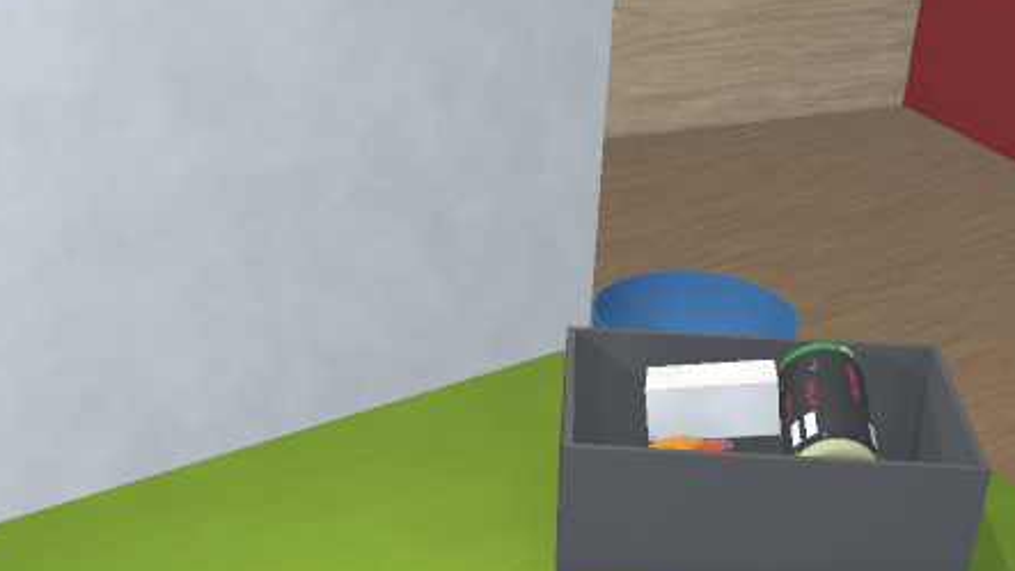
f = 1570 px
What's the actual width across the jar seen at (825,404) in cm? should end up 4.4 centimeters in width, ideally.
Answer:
6.6 centimeters.
